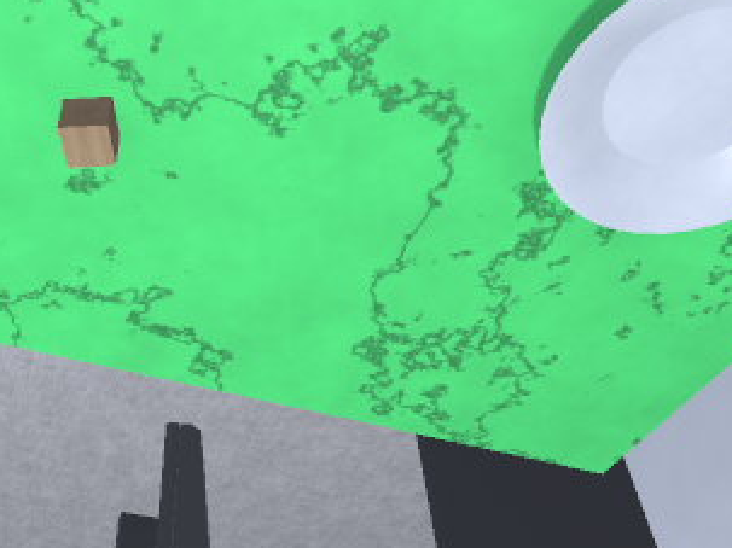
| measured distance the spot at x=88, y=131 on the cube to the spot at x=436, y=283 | 0.24 metres |
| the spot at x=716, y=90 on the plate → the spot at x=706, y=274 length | 0.15 metres |
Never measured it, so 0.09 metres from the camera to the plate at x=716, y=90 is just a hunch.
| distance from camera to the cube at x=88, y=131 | 0.43 metres |
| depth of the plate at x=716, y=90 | 0.48 metres |
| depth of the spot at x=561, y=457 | 0.72 metres |
